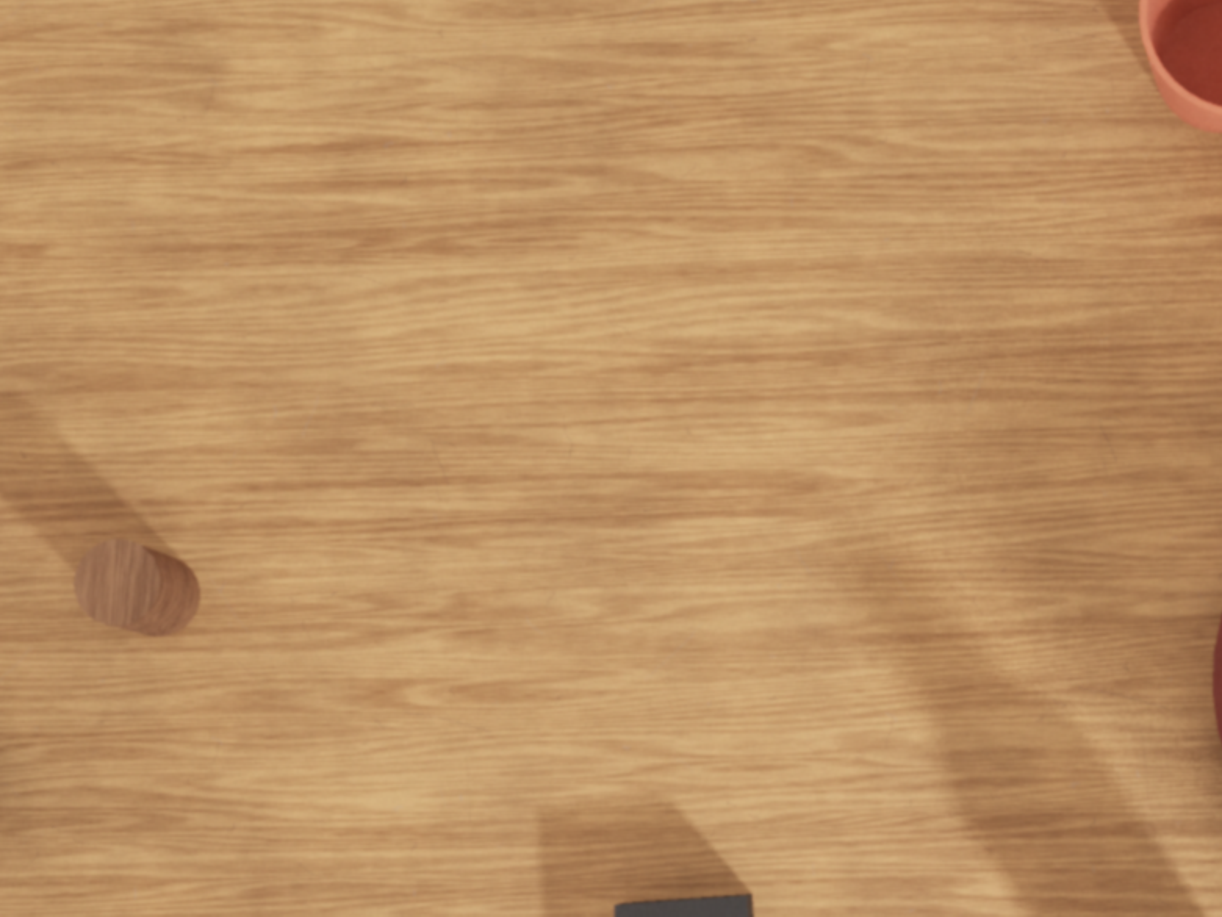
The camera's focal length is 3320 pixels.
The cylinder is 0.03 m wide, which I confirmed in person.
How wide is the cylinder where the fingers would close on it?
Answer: 0.03 m.
